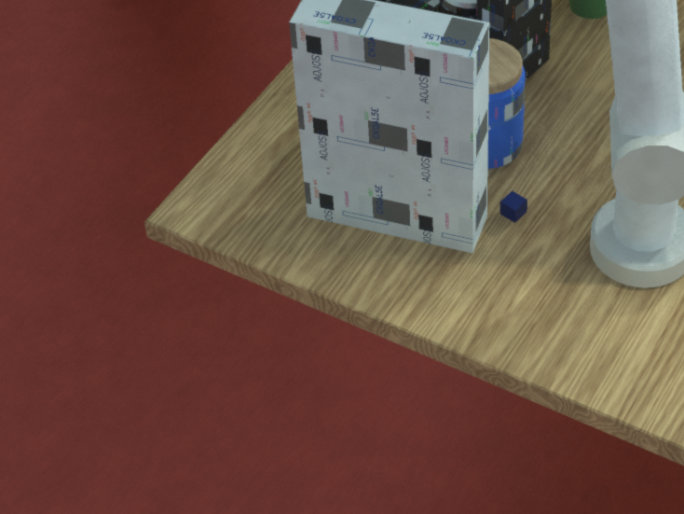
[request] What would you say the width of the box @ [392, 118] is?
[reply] 0.2 m
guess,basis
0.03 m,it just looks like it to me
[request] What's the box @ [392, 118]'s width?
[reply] 0.2 m
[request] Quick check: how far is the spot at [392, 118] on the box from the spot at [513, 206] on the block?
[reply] 0.21 m
